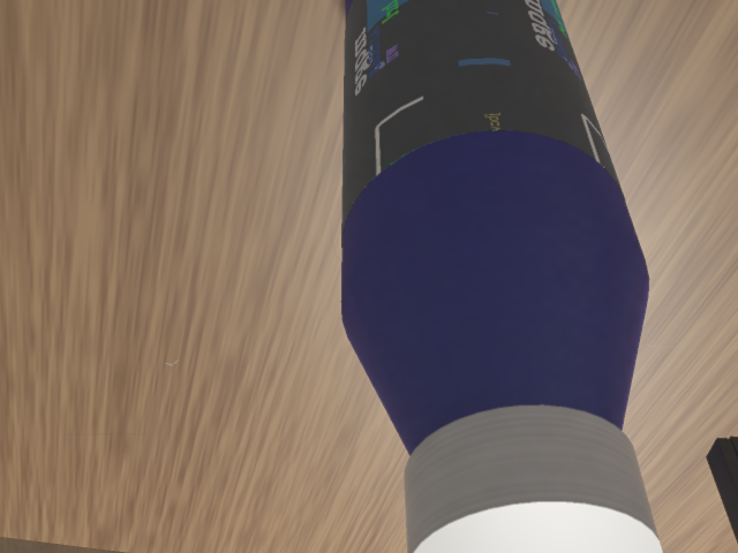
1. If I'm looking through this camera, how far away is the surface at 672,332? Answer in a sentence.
The camera sees the surface at 672,332 at a depth of 28.7 cm.
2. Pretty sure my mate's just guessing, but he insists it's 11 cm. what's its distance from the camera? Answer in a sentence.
The z-distance from the camera to the surface at 672,332 is 28.7 cm.
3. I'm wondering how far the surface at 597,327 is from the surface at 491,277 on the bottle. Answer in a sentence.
The direct distance between the surface at 491,277 on the bottle and the surface at 597,327 works out to 1.5 cm.
